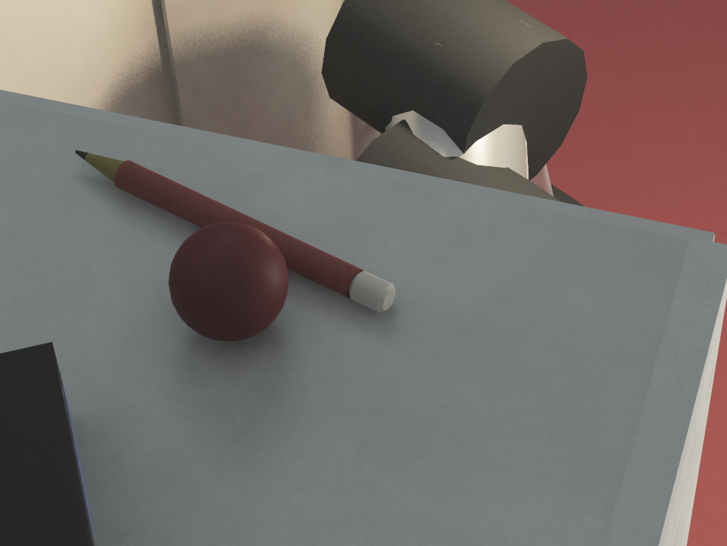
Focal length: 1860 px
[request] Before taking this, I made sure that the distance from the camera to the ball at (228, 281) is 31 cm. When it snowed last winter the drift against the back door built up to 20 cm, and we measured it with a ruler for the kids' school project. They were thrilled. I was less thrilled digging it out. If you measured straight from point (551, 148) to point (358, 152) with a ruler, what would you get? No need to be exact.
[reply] 18 cm
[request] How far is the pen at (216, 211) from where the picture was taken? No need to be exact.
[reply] The depth is 34 cm.
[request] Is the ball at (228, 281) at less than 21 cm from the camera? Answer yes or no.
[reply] No
